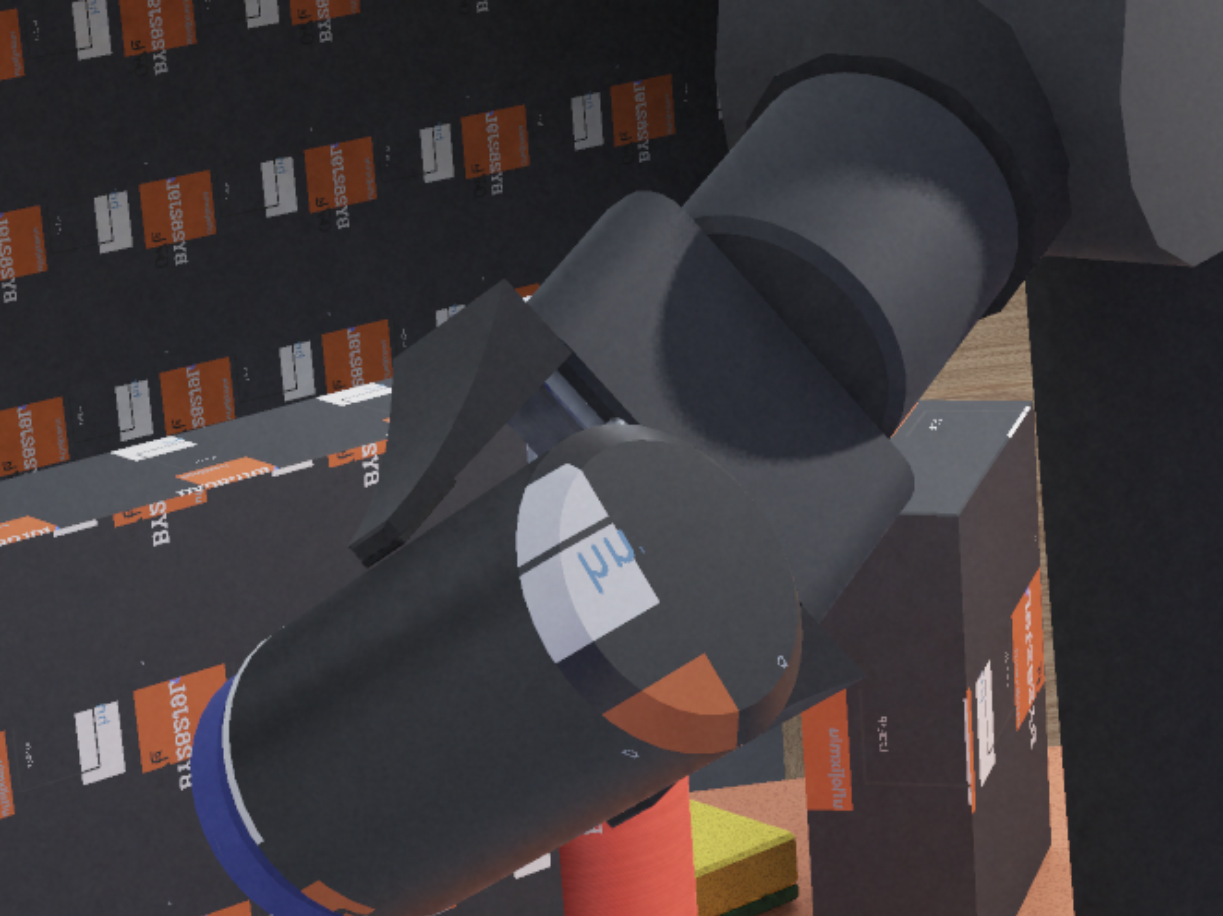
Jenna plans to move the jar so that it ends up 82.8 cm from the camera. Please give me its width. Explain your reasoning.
Distance ≈ 89.2 cm
Opposite edges: (399, 549), (586, 831)
Size in the image = √((586 − 399)² + (831 − 549)²) = 338 px
Focal length ≈ 4380 px
Real size = distance × size in the image ÷ focal length = 89.2 × 338 ÷ 4380 = 6.9 cm
